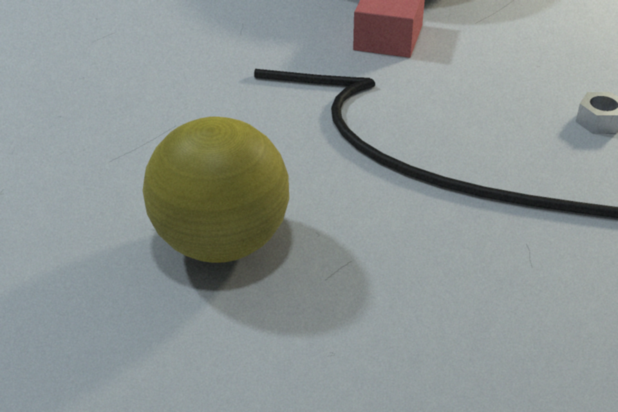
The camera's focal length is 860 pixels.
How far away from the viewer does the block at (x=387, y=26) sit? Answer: 0.588 meters
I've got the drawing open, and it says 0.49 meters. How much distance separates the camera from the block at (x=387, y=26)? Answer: 0.49 meters
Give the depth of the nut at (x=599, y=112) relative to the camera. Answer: 0.435 meters
